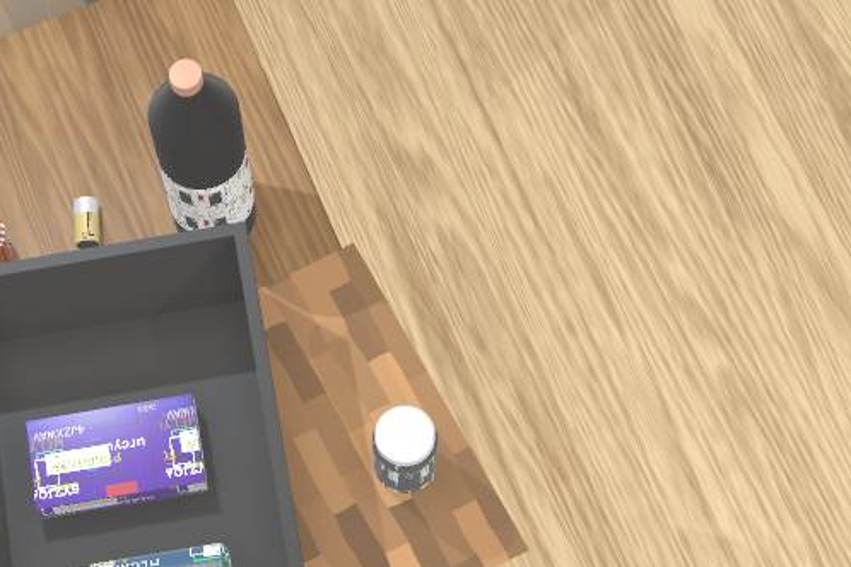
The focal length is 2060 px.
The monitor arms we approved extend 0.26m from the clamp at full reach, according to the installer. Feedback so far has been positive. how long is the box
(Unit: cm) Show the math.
Depth ≈ 205.2 cm
Edges: (31, 470), (200, 442)
Apparent size = √((200 − 31)² + (470 − 442)²) = 171 px
Real size = depth × apparent size / focal length = 205.2 × 171 / 2060 = 17.0 cm
